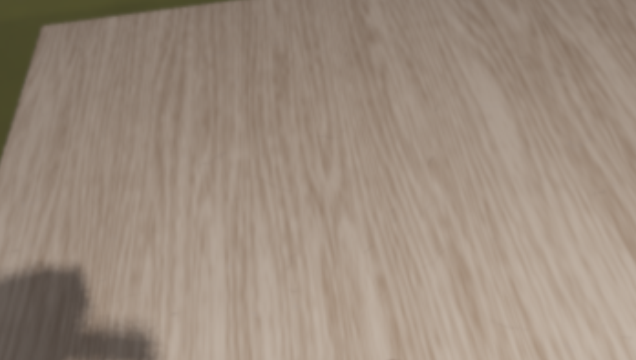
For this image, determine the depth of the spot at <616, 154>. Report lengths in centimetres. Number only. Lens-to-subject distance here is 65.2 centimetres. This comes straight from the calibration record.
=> 65.2
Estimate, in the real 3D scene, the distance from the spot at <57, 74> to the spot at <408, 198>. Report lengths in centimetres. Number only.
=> 42.1
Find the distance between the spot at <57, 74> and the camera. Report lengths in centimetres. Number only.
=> 78.7
